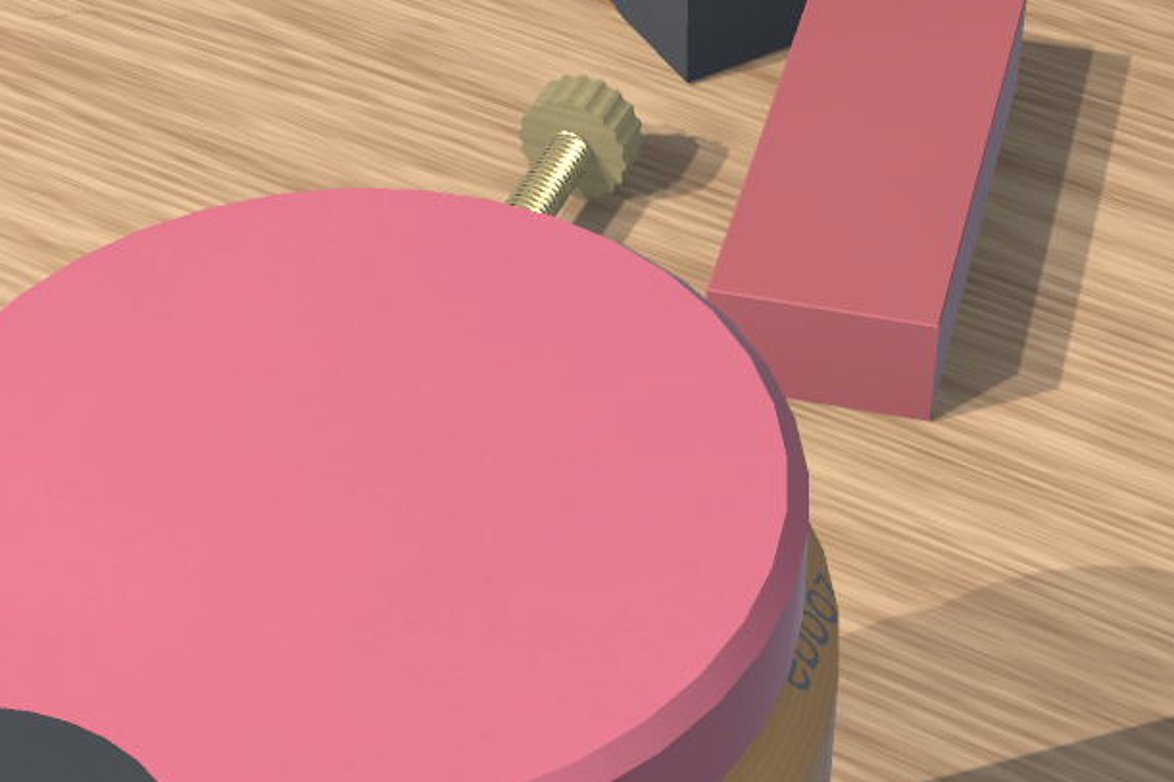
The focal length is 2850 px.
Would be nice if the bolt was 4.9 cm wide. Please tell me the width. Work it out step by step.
Distance from the camera ≈ 46.4 cm
Edge pixels: (520, 136), (637, 158)
Size in the image = √((637 - 520)² + (158 - 136)²) = 119 px
Physical size = distance from the camera × size in the image / focal length = 46.4 × 119 / 2850 = 1.9 cm
